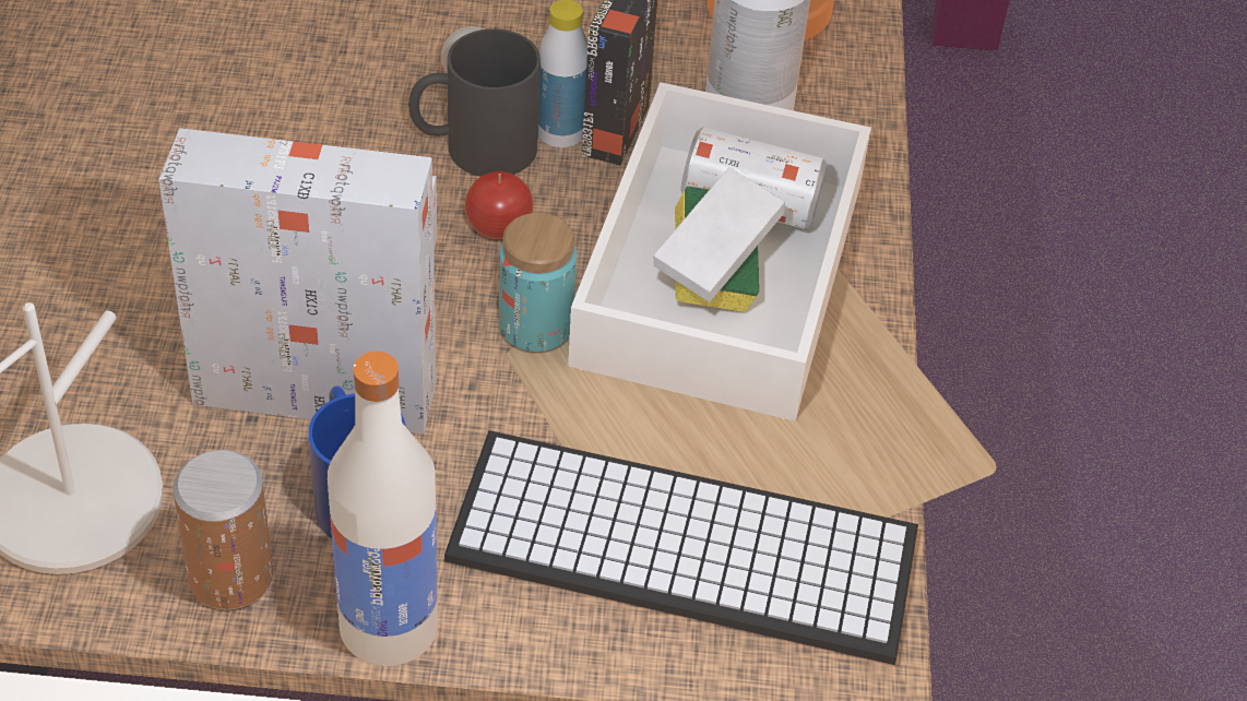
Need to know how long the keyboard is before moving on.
0.36 metres
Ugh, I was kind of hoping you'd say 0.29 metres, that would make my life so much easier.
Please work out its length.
0.36 metres
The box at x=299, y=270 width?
0.21 metres
